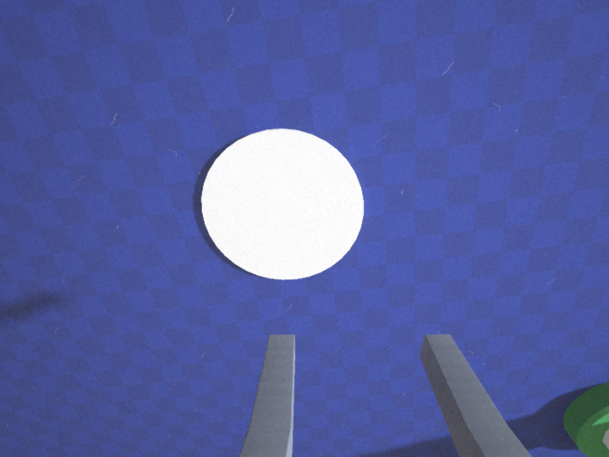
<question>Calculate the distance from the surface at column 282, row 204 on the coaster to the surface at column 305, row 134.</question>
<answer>4.6 cm or so.</answer>
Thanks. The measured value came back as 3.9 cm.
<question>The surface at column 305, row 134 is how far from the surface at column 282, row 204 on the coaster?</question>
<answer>No need to estimate: it's 3.9 cm.</answer>
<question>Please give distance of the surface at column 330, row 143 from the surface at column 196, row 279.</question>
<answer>11.7 cm</answer>
